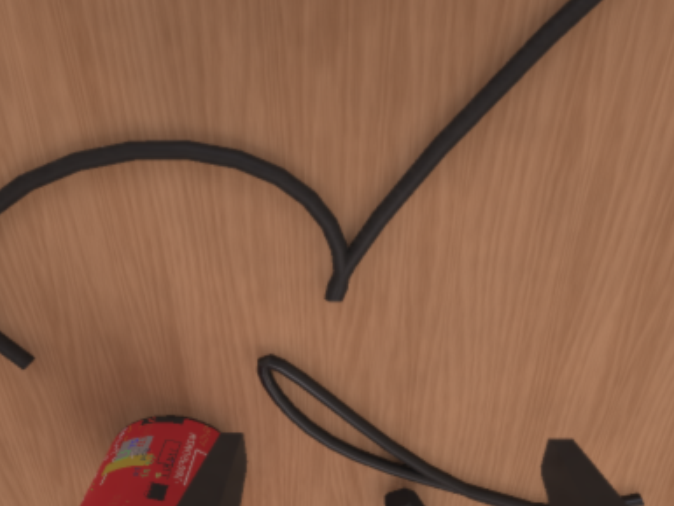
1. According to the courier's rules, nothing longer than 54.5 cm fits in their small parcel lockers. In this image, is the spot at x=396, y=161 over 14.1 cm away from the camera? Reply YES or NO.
YES.
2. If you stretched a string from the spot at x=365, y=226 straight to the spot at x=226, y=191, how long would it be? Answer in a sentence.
As the crow flies, the spot at x=365, y=226 to the spot at x=226, y=191 is 5.3 cm.
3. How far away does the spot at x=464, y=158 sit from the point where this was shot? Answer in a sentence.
The z-distance from the camera to the spot at x=464, y=158 is 18.1 cm.
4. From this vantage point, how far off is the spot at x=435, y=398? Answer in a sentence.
The distance from the camera to the spot at x=435, y=398 is 23.7 cm.
